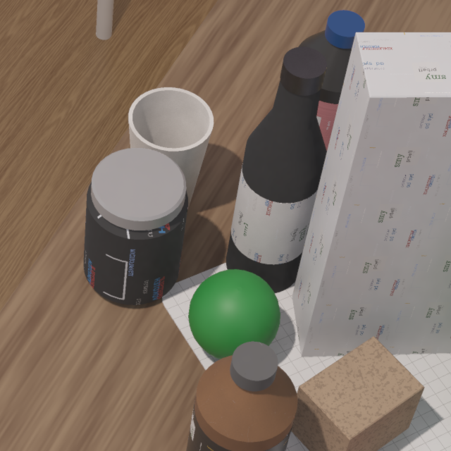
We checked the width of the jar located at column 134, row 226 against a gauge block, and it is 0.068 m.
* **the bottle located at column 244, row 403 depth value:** 0.888 m
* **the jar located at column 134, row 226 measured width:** 0.068 m
